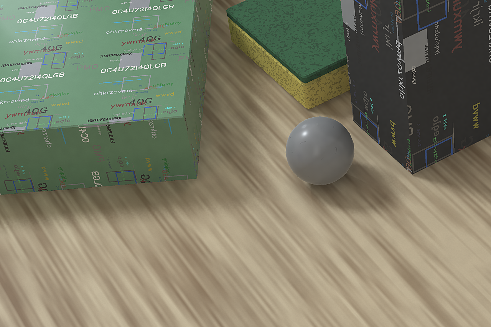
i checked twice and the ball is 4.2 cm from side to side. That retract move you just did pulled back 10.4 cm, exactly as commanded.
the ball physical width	4.2 cm.
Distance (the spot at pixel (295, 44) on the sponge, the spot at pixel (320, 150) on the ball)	12.1 cm.
